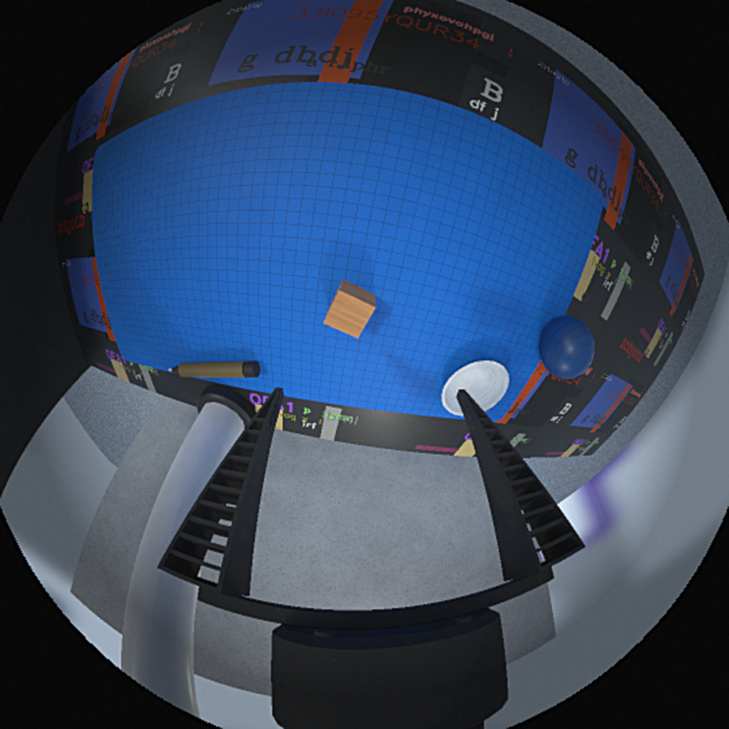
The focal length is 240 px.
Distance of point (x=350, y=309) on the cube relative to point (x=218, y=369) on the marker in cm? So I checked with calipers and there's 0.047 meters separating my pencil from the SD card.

17.1 cm

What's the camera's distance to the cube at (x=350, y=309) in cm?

18.4 cm

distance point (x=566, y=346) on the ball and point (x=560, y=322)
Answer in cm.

2.8 cm

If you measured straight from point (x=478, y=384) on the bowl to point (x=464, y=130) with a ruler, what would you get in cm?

26 cm

